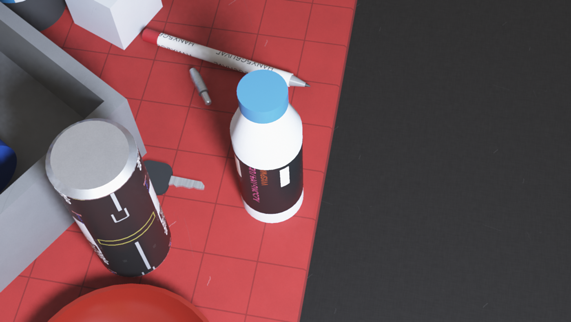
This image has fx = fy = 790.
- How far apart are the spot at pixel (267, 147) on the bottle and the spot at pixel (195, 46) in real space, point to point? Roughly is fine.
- 19 centimetres.
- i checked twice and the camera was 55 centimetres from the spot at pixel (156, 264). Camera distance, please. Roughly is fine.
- 55 centimetres.
